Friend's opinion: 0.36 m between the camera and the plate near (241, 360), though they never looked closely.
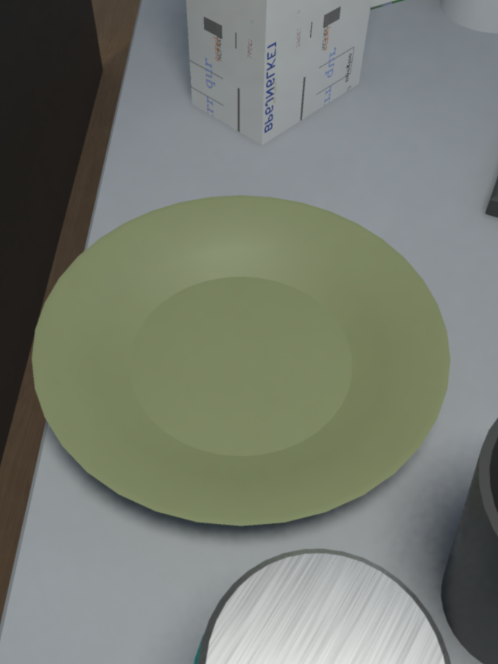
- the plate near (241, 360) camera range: 0.33 m
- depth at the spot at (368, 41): 0.52 m
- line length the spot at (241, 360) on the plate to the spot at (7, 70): 1.08 m
